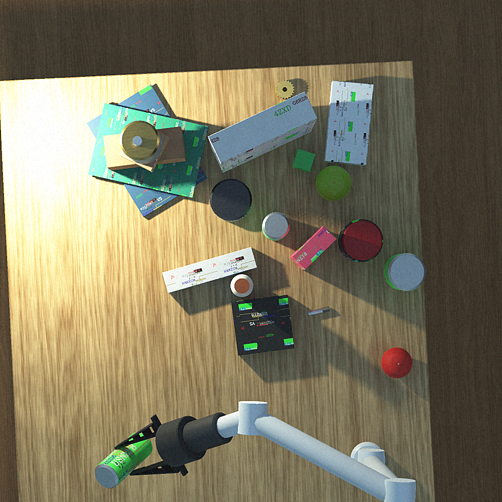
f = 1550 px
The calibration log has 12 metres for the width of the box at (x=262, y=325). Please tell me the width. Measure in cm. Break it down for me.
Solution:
12 metres can't be right, so I'll go by the picture.
Depth ≈ 309.7 cm
Edges: (234, 328), (290, 321)
Apparent size = √((290 - 234)² + (328 - 321)²) = 56 px
Real size = depth × apparent size / focal length = 309.7 × 56 / 1550 = 11.2 cm
